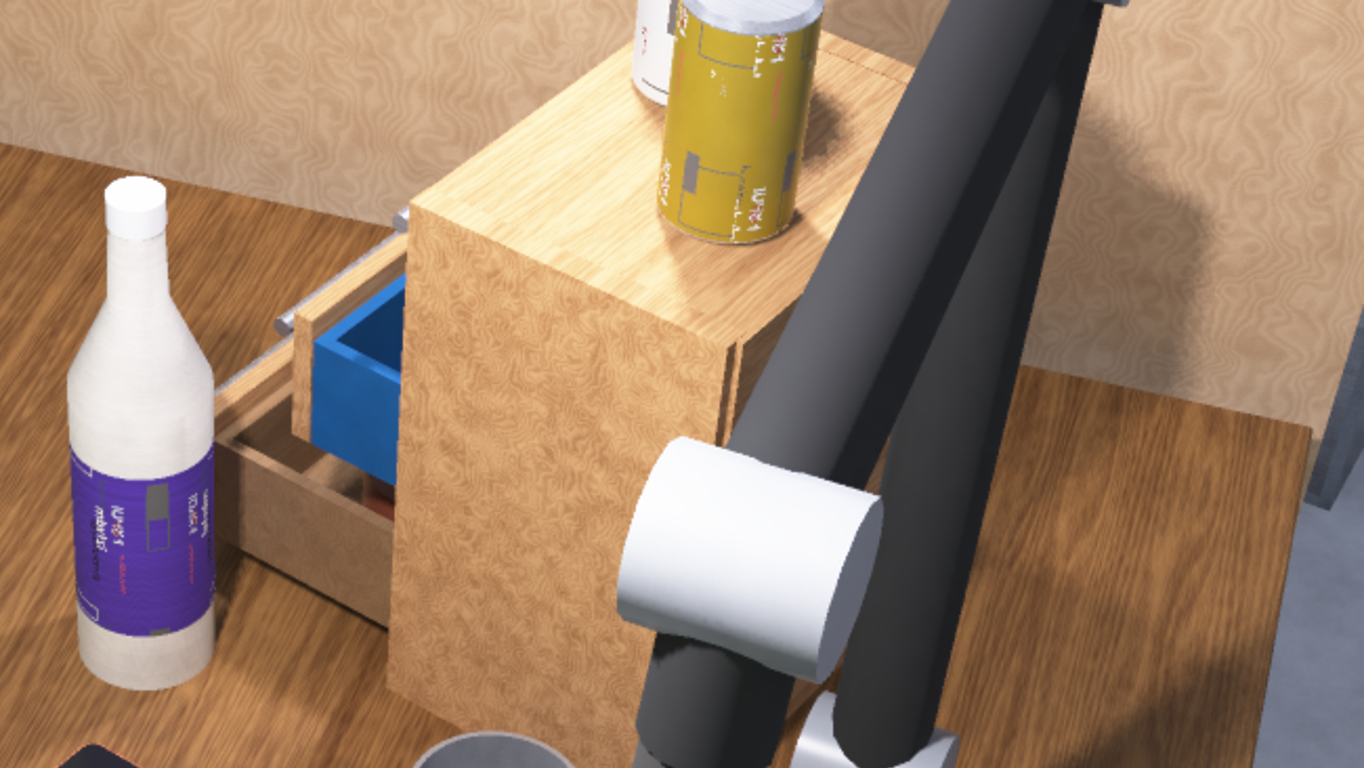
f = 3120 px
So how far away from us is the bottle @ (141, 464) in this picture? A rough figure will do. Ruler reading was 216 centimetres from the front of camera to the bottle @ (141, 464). 216 centimetres
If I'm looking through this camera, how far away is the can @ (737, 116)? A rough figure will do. roughly 192 centimetres
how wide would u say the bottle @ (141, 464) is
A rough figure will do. roughly 10 centimetres
